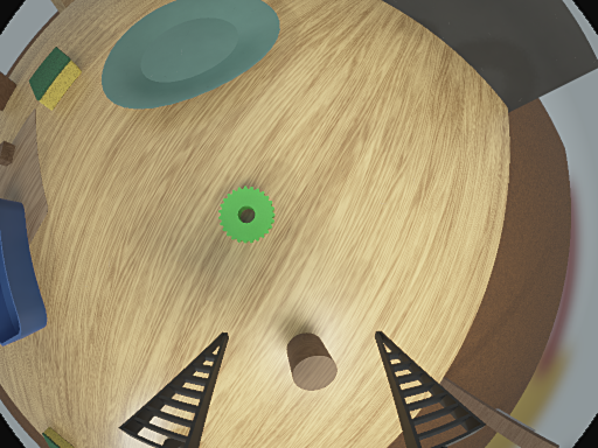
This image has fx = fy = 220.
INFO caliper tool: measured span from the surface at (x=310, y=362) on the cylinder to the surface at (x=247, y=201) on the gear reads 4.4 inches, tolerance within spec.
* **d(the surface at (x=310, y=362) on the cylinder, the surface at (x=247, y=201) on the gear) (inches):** 4.4
